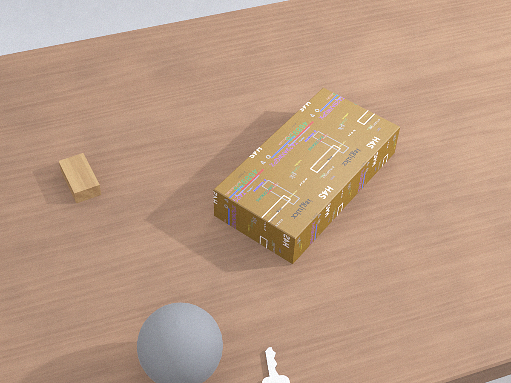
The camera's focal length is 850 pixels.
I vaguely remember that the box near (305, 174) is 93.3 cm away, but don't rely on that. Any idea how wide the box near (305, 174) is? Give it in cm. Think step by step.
Distance from the camera ≈ 79.9 cm
Edges: (270, 137), (345, 206)
Size in the image = sqrt((345 - 270)^2 + (206 - 137)^2) = 102 px
Physical size = distance from the camera * size in the image / focal length = 79.9 * 102 / 850 = 9.6 cm
